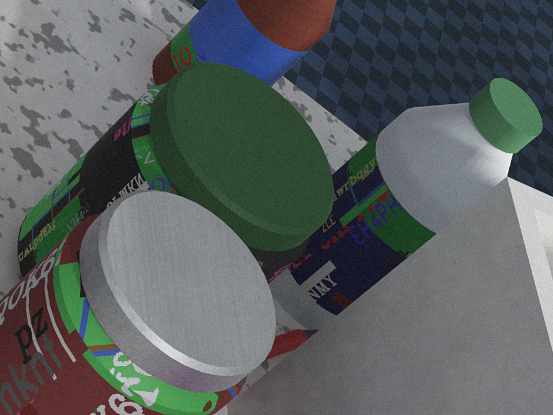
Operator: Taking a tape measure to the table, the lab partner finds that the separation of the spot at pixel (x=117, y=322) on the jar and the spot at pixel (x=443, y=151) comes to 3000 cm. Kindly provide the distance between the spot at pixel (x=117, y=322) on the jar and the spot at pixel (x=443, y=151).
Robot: I think there's been a mix-up: it looks like 23.6 cm, not 3000 cm.
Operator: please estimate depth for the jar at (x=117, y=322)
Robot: 57 cm
